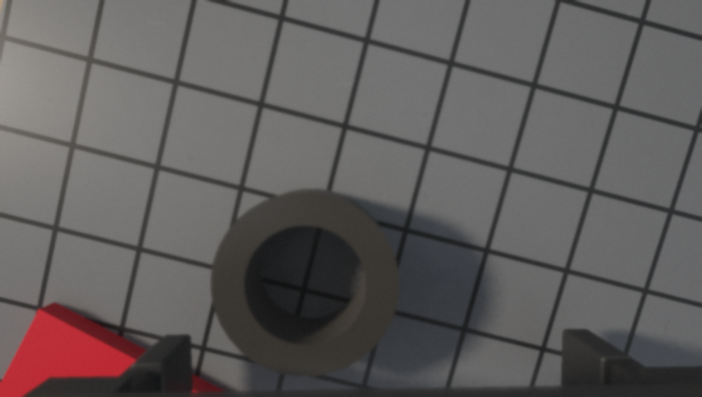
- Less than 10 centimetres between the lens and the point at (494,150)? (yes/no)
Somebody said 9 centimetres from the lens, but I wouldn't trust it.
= No
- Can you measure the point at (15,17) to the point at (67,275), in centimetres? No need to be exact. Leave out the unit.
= 8
